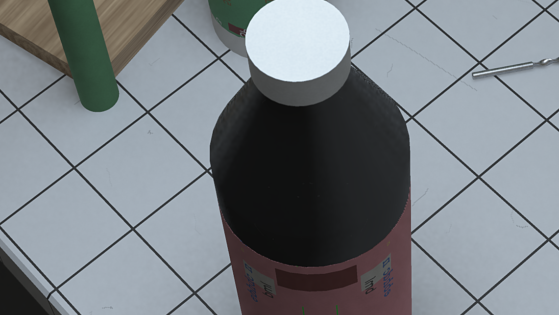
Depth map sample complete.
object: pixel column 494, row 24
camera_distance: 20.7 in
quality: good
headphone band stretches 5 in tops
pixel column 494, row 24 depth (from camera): 20.7 in
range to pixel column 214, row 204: 19.7 in
